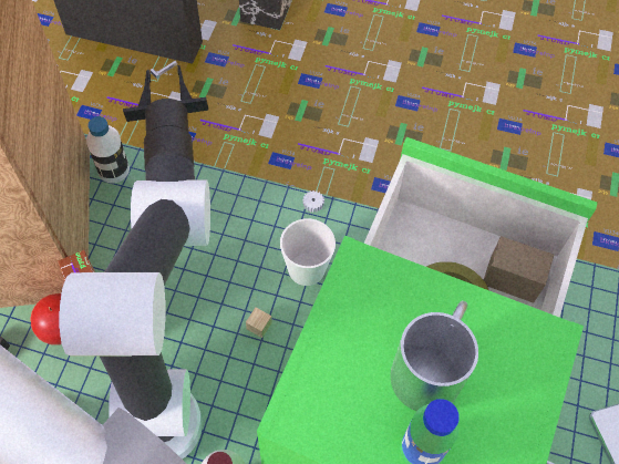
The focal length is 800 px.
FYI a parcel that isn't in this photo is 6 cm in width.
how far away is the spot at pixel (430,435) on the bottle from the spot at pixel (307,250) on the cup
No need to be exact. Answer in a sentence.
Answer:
In the real scene, the spot at pixel (307,250) on the cup and the spot at pixel (430,435) on the bottle are separated by 55 cm, point to point.
